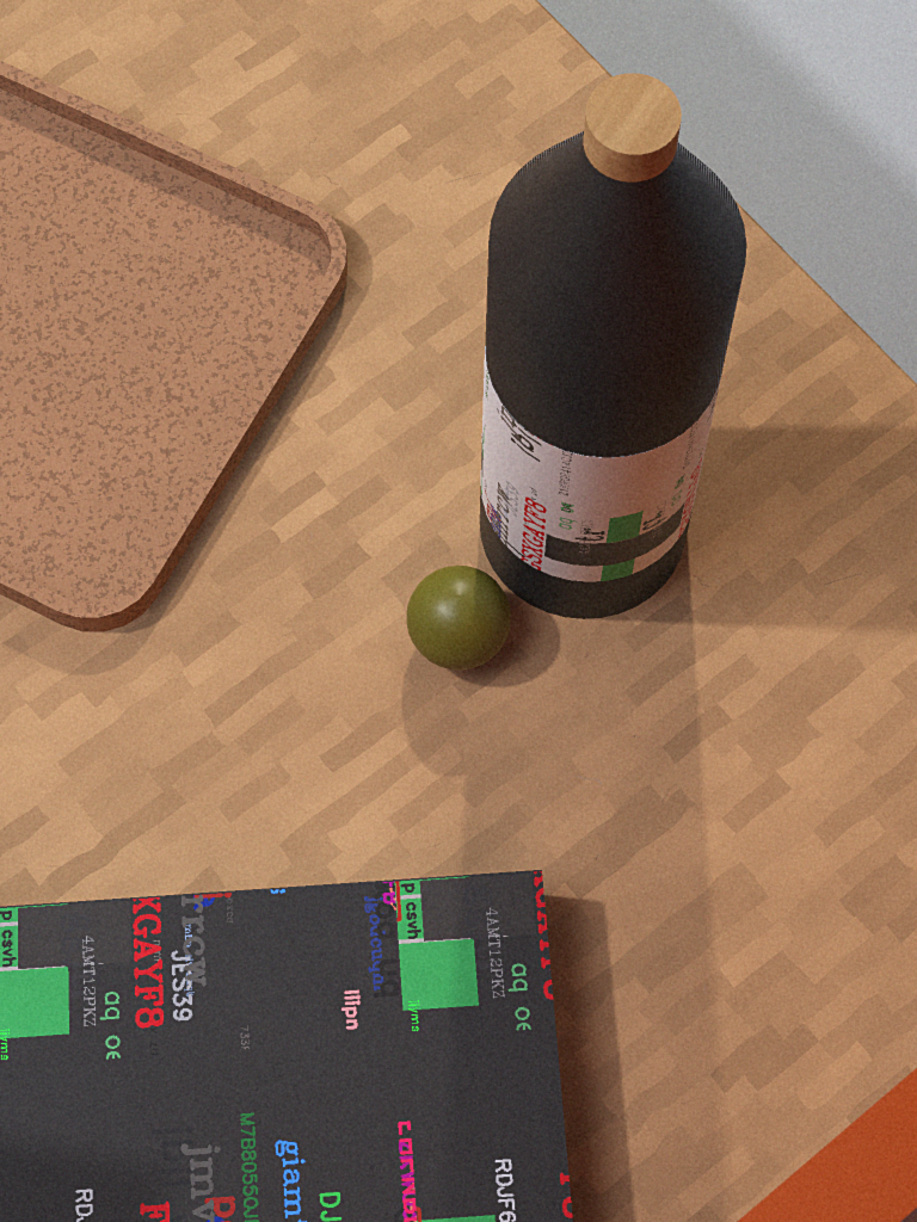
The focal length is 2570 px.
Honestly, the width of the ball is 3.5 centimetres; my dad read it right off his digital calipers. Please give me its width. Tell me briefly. In reality, the ball is 3.5 centimetres wide.
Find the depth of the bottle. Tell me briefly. The depth of the bottle is 71.6 centimetres.
